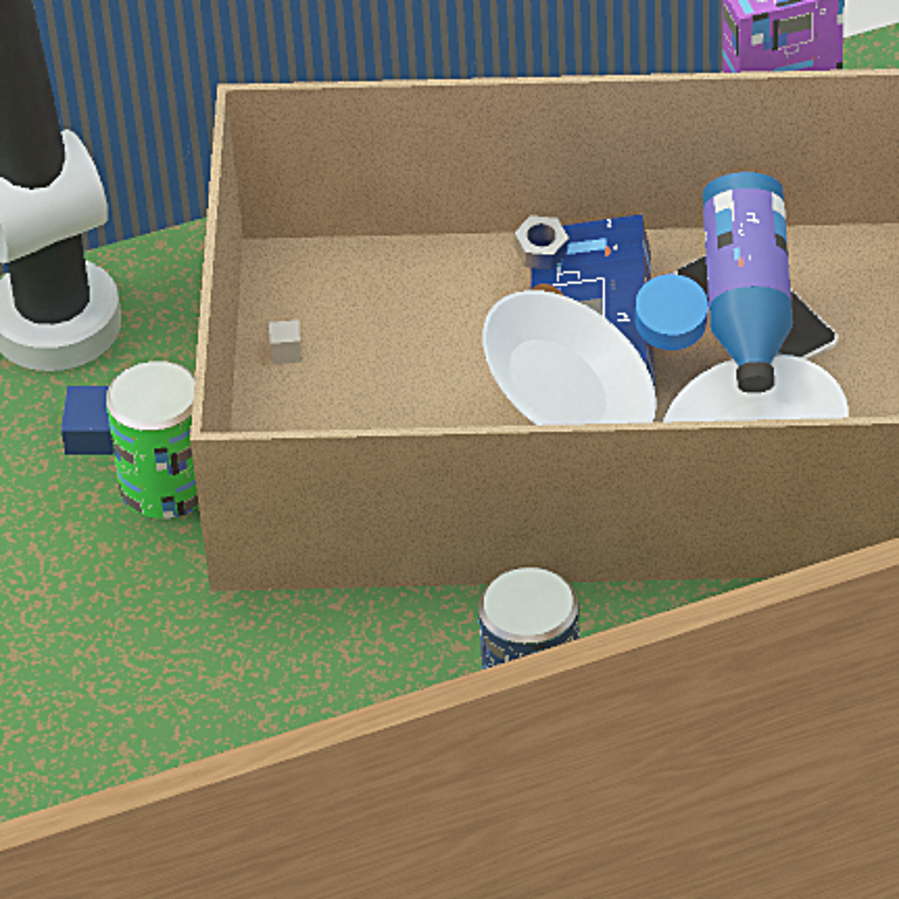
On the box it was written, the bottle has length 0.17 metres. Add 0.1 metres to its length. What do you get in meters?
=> 0.27 metres
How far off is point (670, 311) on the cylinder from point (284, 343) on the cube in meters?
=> approximately 0.3 metres
